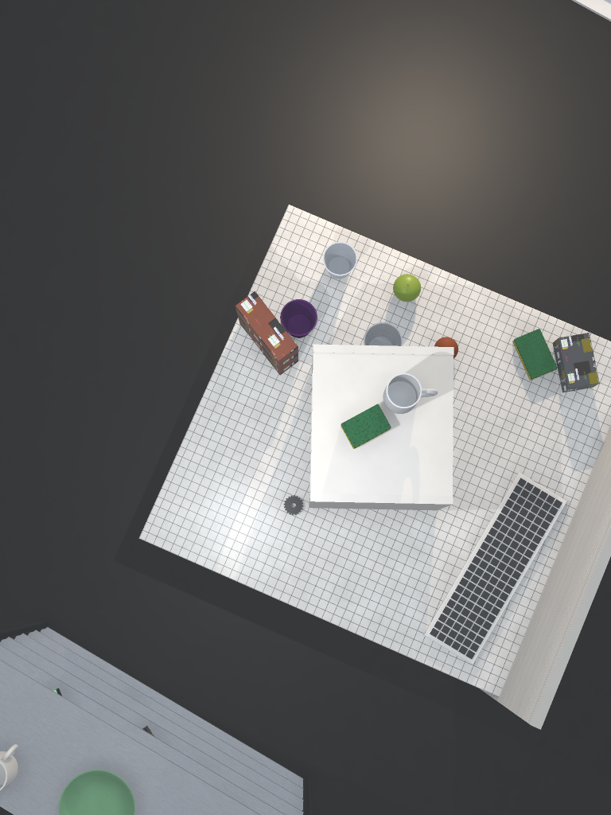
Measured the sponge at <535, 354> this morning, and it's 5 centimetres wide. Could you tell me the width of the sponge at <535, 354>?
5 centimetres
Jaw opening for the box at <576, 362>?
6 centimetres
